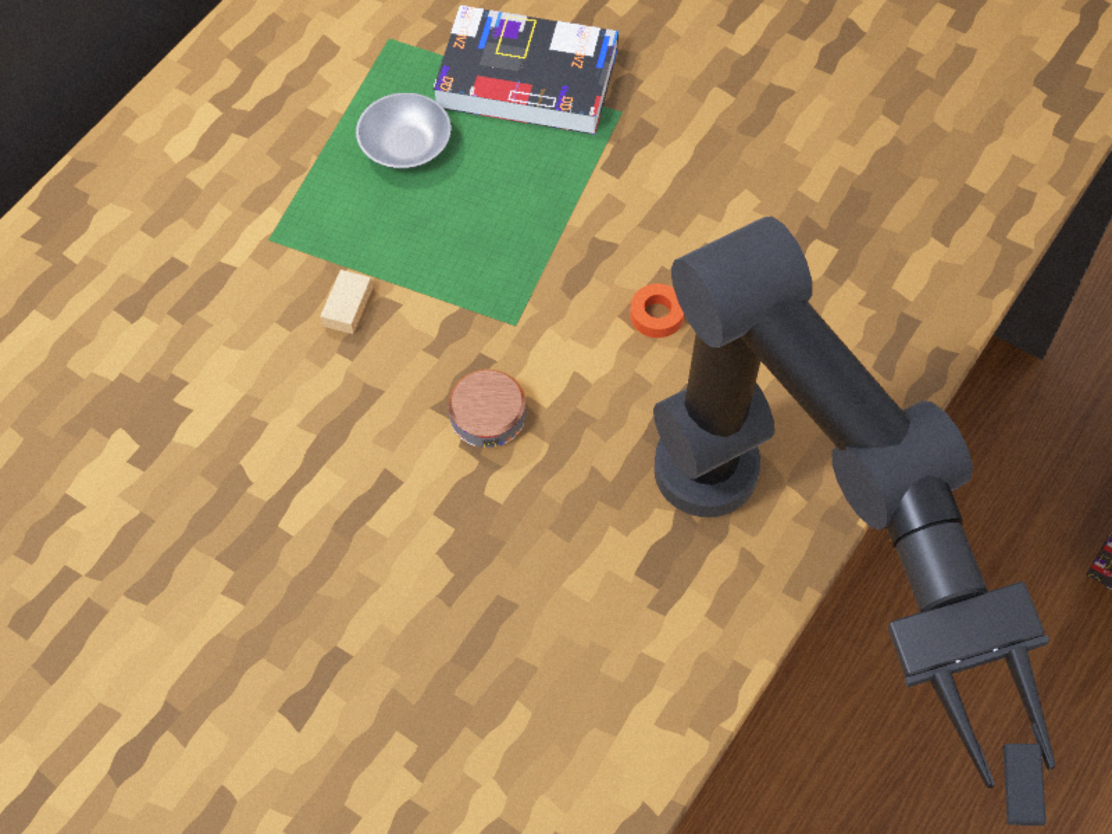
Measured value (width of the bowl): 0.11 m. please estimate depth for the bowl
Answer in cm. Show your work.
Actual size ≈ 11.0 cm (your figure)
Edges: (356, 130), (449, 130)
Size in pixels = 449 - 356 = 93 px
Focal length ≈ 1680 px
Distance from the camera = focal length · actual size / size in pixels = 1680 · 11.0 / 93 = 198.7 cm
